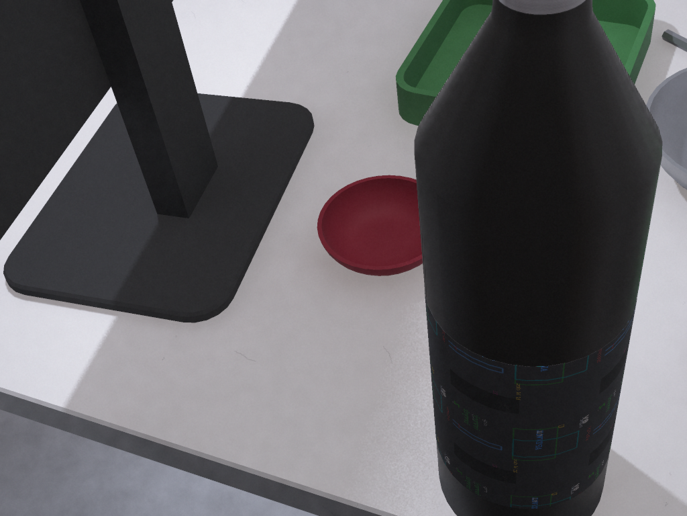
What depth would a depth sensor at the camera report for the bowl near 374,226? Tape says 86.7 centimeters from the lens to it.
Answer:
86.7 centimeters
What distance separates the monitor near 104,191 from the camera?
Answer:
93 centimeters
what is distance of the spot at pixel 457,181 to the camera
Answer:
43.1 centimeters
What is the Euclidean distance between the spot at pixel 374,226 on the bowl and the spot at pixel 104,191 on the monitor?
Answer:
27.4 centimeters
